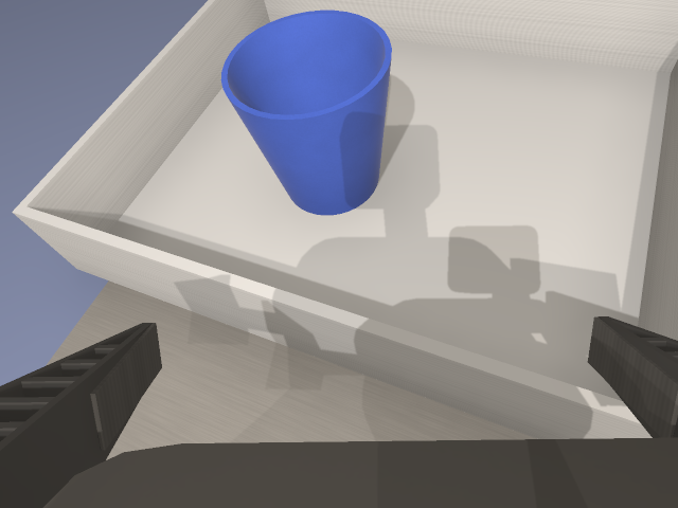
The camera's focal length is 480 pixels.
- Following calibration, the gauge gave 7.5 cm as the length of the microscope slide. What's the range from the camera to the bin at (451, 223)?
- around 26.6 cm
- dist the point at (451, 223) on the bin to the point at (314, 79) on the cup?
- around 11.3 cm
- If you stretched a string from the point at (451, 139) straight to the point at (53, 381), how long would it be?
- around 26.1 cm
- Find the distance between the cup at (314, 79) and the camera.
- around 27.5 cm
